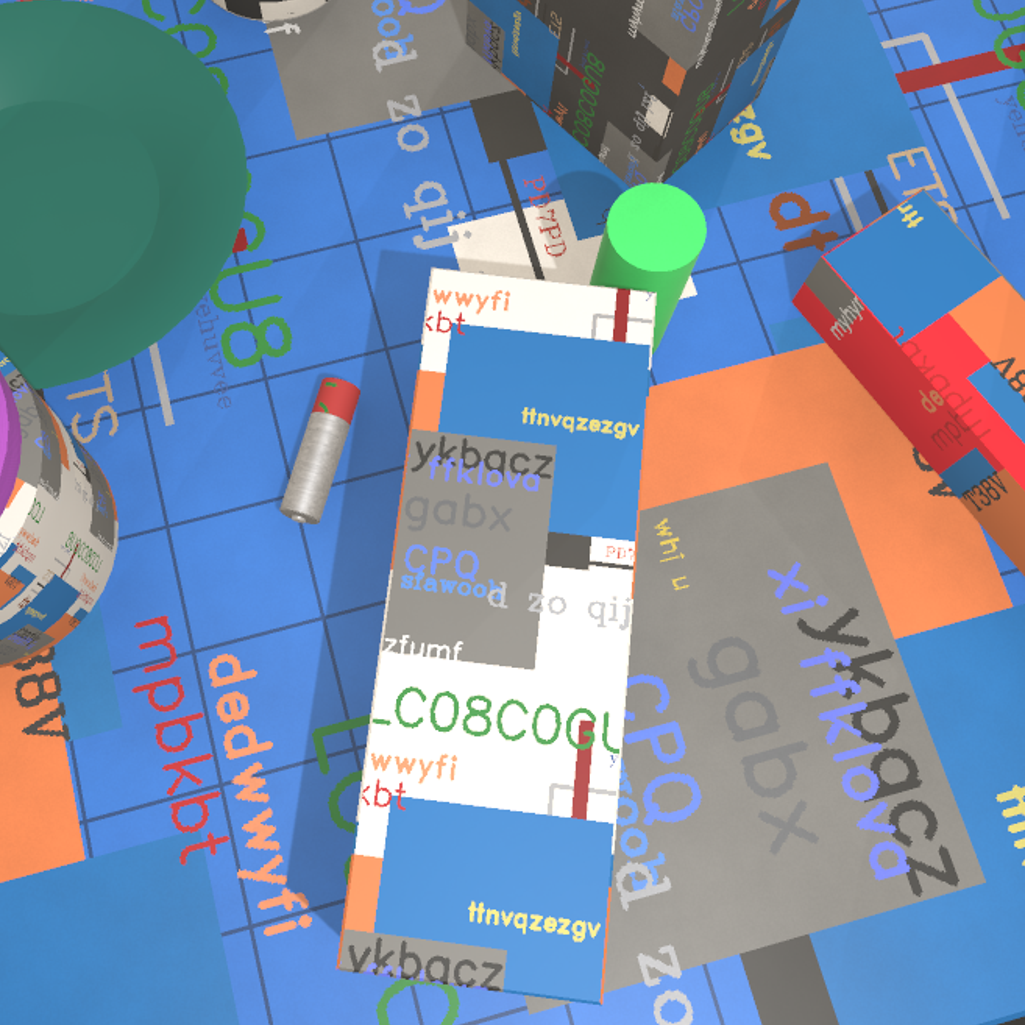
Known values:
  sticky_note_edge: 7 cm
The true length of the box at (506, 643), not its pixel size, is 20.1 cm.
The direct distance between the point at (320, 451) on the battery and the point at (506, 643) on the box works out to 11.3 cm.
